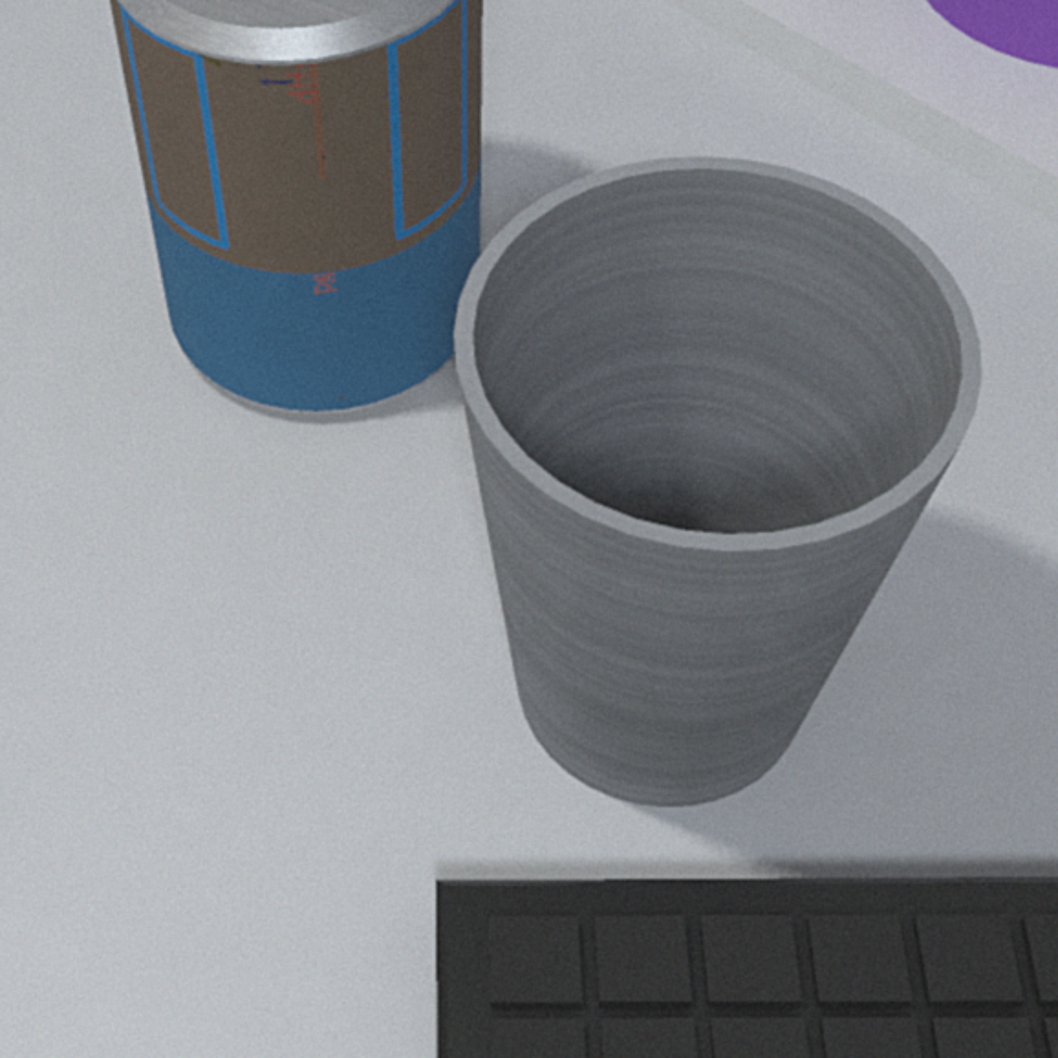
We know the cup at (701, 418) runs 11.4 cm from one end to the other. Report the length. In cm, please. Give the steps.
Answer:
Real size = 11.4 cm (your figure)
No estimate is needed, so the answer is 11.4 cm.
